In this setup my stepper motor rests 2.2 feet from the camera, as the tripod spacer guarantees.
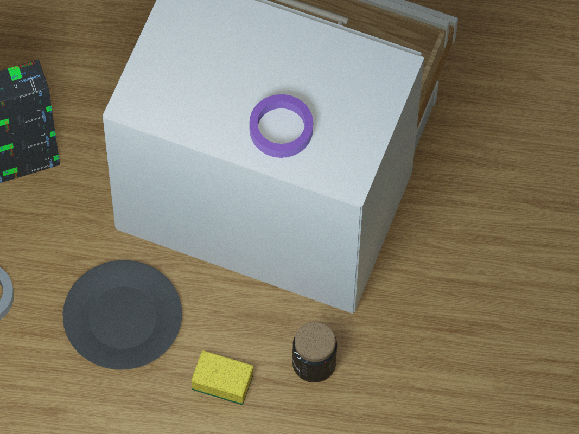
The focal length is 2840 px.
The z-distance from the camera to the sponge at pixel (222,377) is 15.7 feet.
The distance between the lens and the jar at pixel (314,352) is 15.5 feet.
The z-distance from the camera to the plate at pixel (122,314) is 16 feet.
